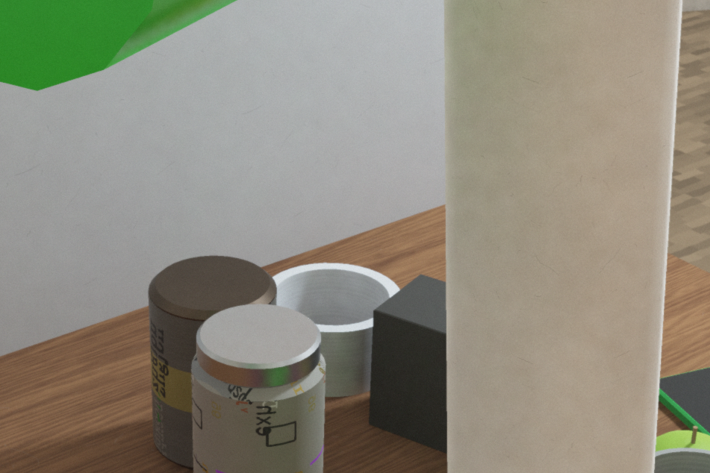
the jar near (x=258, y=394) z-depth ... 79.2 cm
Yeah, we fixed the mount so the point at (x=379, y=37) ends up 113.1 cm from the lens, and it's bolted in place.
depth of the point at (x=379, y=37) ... 113.1 cm
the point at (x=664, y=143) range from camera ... 53.4 cm
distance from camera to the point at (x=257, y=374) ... 78.7 cm
